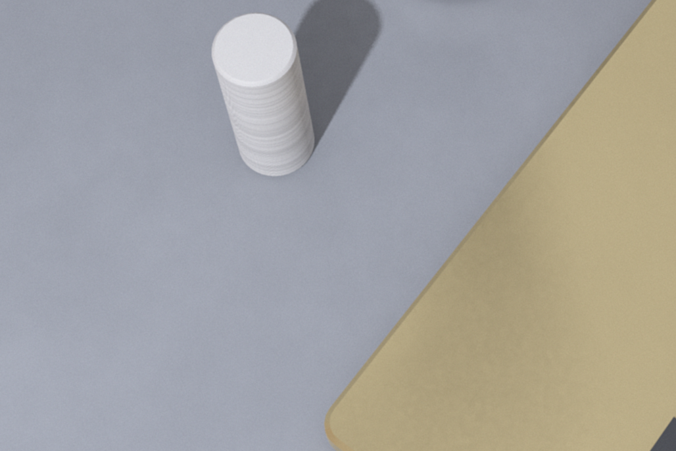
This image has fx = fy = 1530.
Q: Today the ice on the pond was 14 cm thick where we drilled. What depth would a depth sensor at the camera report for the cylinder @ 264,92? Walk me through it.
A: Actual size ≈ 2.7 cm
Endpoints: (225, 104), (304, 84)
Apparent size = √((304 - 225)² + (104 - 84)²) = 81 px
Distance from the camera = focal length × actual size / apparent size = 1530 × 2.7 / 81 = 51.0 cm
